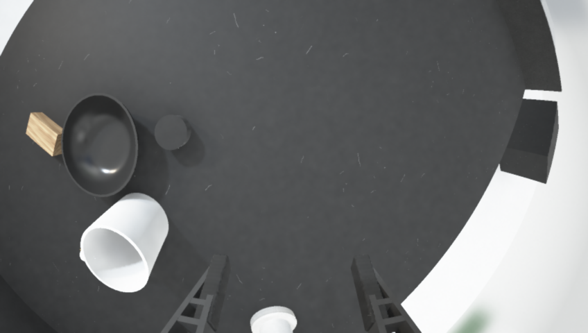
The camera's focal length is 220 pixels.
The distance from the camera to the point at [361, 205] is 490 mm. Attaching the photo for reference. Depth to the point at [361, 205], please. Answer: 490 mm.
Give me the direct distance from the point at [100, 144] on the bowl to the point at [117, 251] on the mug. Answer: 202 mm.
